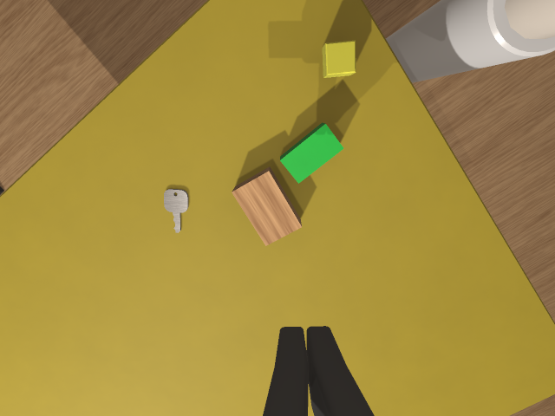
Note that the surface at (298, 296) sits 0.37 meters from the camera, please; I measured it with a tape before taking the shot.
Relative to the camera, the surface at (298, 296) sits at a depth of 0.37 meters.
